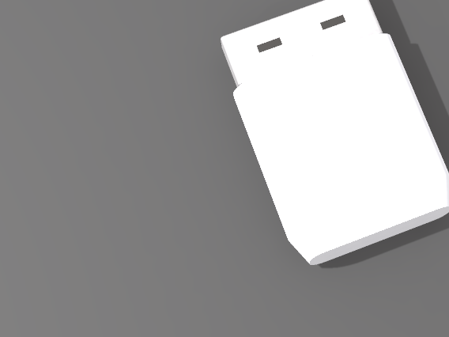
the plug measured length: 5.1cm
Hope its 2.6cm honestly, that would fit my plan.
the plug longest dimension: 5.1cm
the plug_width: 3.5cm
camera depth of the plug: 32.2cm
